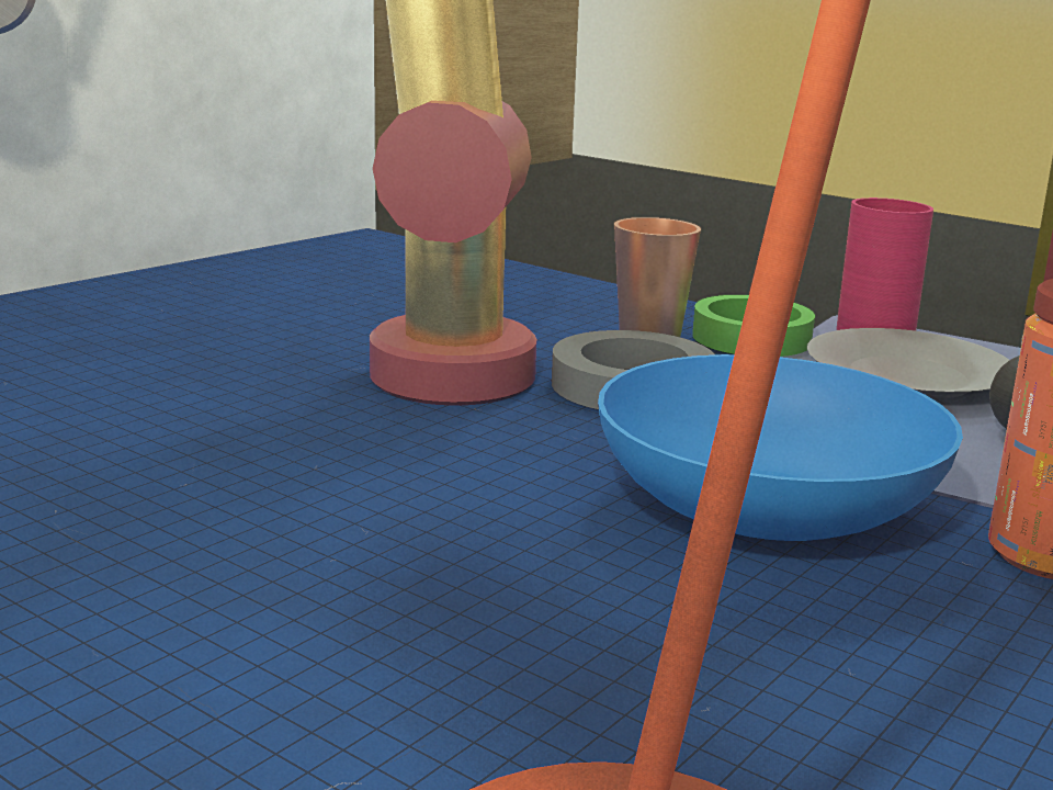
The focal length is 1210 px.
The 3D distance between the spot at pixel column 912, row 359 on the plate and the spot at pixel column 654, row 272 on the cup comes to 21.6 cm.
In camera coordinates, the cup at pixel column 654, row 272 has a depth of 91.6 cm.
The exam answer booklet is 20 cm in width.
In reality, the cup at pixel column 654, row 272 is 5.7 cm wide.
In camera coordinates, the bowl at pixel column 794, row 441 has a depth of 74.3 cm.
